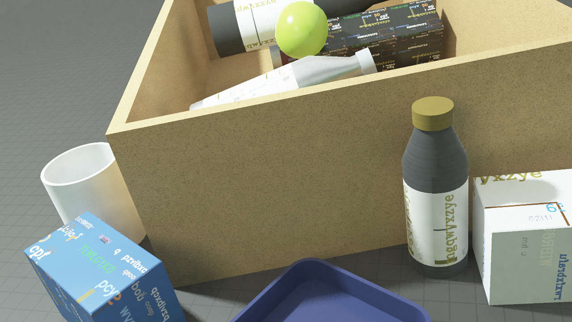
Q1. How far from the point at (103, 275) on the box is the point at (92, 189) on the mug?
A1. Looks like 13 cm.

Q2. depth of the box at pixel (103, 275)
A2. The camera is 40.4 cm from the box at pixel (103, 275).

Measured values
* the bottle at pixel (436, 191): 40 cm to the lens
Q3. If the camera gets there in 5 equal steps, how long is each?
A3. It works out to 8 cm.

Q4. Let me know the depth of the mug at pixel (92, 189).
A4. The depth is 51.1 cm.

